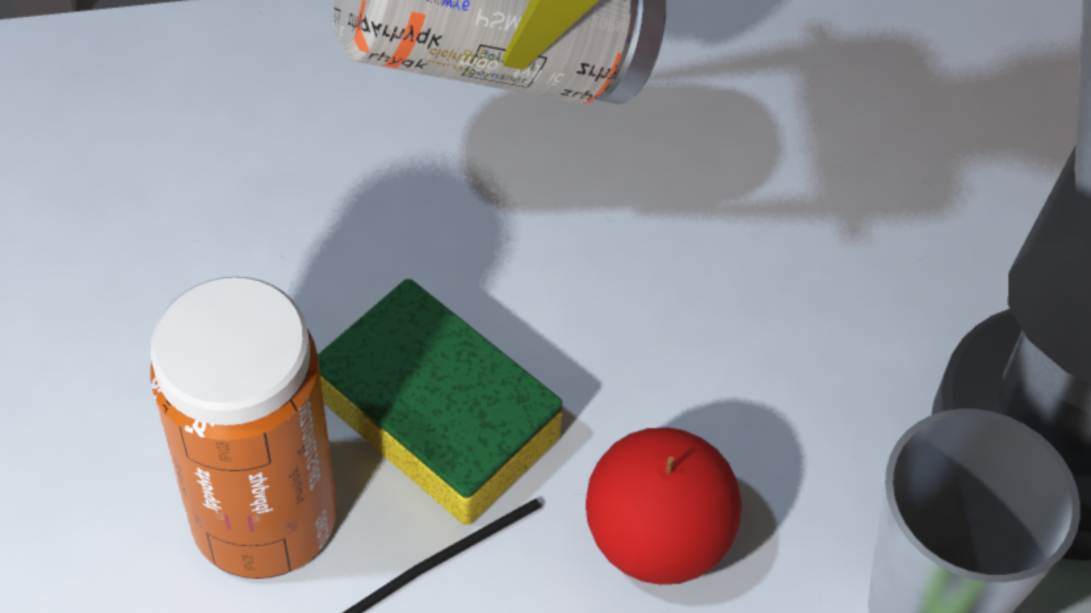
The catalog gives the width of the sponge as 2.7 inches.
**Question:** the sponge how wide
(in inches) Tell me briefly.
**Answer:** 2.7 inches

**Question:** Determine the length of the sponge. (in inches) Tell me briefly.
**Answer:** 4 inches.

